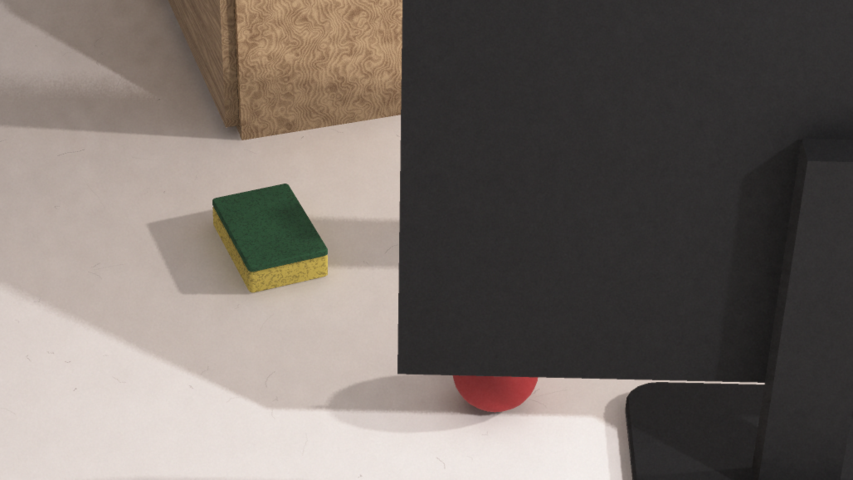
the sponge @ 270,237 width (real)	0.2 feet
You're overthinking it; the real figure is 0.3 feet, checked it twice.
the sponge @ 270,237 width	0.3 feet
